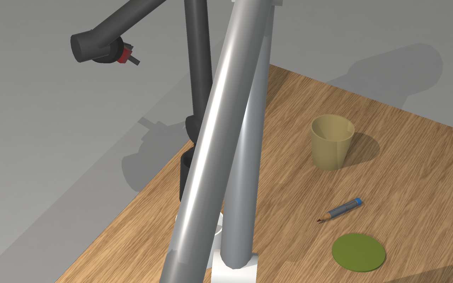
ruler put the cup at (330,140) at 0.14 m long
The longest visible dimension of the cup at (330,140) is 0.14 m.
